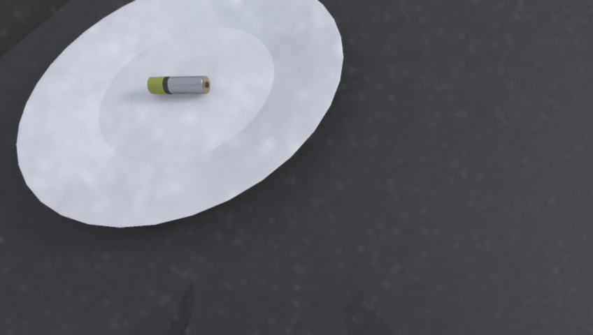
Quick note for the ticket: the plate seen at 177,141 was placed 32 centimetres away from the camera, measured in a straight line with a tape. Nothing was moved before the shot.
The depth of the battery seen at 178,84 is 34 centimetres.
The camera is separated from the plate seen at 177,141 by 32 centimetres.
